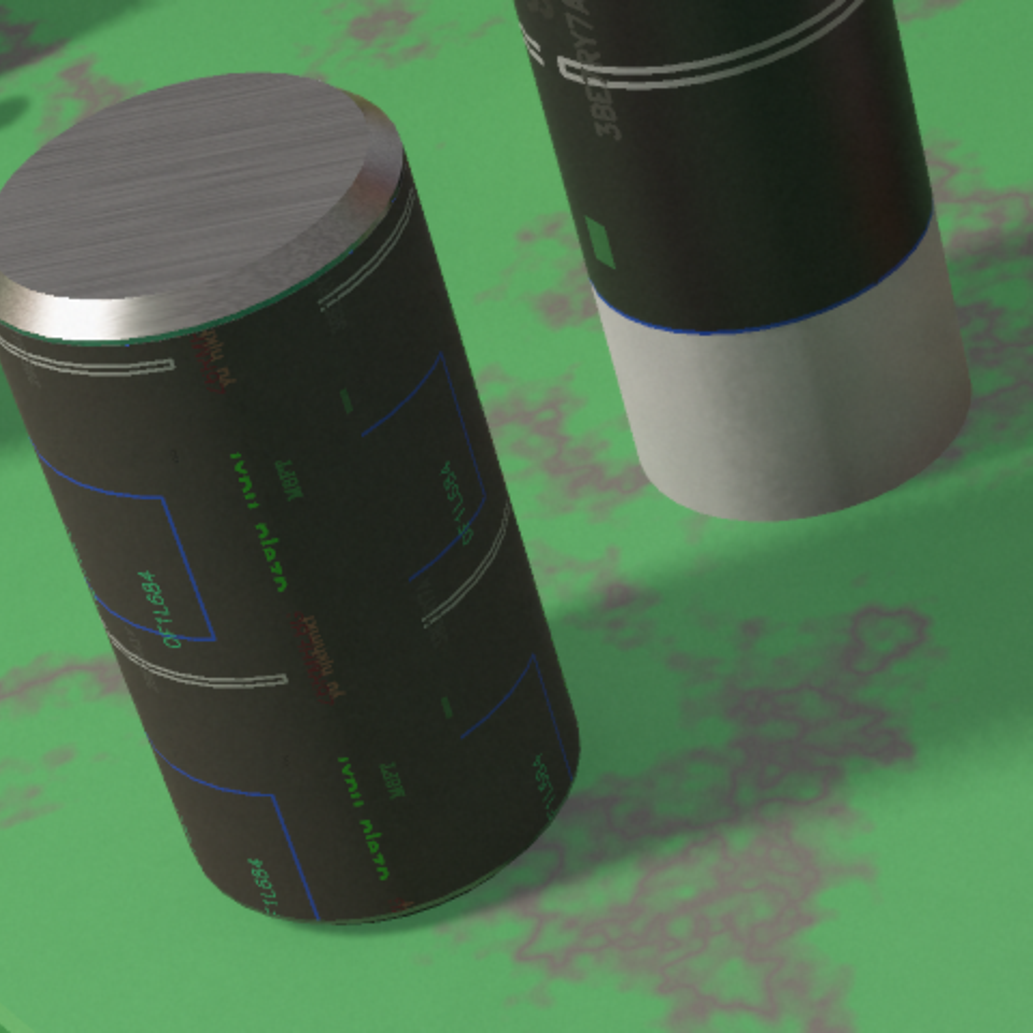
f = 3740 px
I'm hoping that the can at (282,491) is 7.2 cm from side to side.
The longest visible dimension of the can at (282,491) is 13.3 cm.
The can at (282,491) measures 6.4 cm across.
